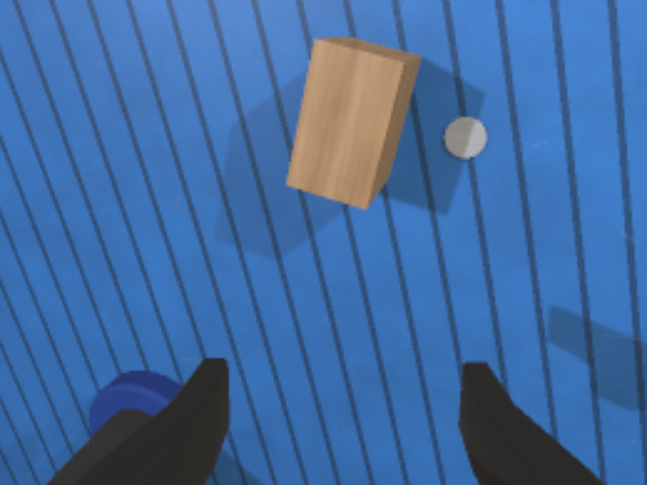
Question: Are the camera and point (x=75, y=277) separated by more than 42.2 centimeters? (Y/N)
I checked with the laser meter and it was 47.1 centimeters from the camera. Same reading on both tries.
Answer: Y

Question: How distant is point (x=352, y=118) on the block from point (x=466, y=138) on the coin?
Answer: 9.3 centimeters

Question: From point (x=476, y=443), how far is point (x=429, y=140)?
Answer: 22.7 centimeters

